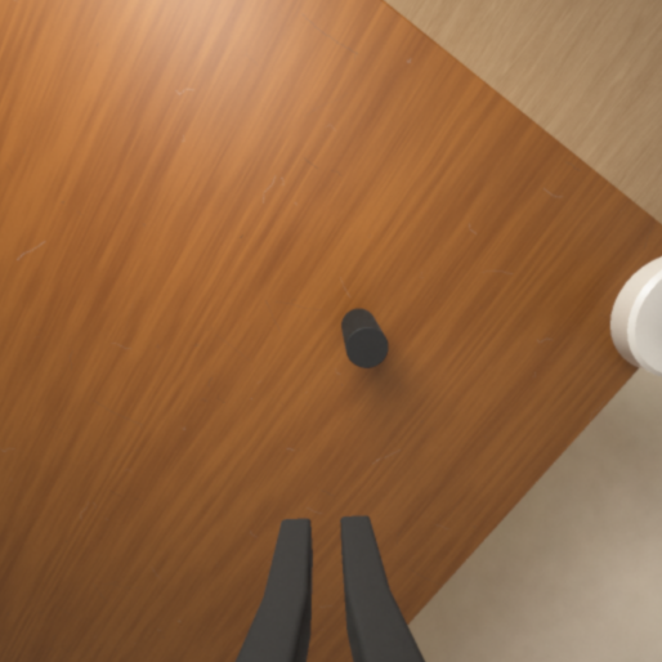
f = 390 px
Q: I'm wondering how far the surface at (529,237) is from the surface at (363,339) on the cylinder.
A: 0.146m
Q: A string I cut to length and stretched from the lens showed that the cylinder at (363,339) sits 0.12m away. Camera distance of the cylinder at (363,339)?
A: 0.12m
